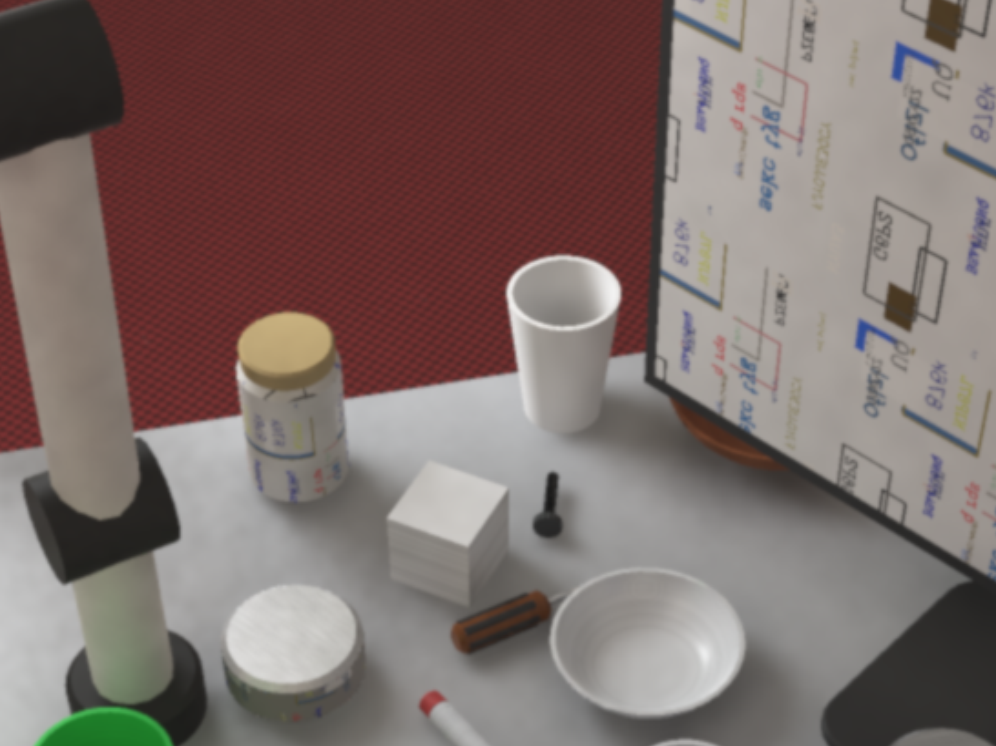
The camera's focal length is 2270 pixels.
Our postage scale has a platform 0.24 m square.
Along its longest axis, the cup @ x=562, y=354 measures 0.12 m.
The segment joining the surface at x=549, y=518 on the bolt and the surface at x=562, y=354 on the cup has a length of 0.11 m.
